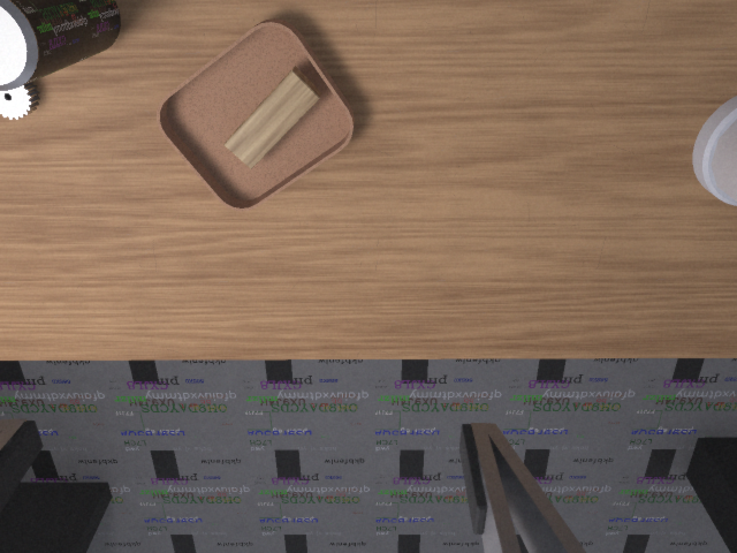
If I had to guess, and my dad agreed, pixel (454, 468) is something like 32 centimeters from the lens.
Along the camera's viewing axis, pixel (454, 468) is 190 centimeters out.
